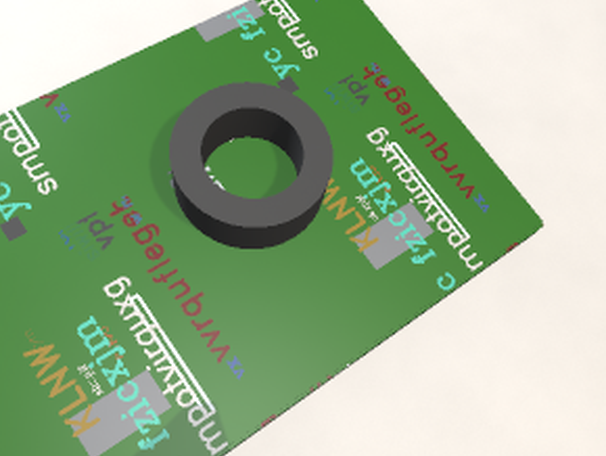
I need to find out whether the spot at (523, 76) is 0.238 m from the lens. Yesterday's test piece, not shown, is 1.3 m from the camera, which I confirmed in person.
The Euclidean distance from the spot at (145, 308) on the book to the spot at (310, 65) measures 0.107 m.
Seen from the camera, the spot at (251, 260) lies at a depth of 0.218 m.
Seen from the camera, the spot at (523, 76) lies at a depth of 0.273 m.
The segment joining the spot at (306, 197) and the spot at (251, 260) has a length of 0.029 m.
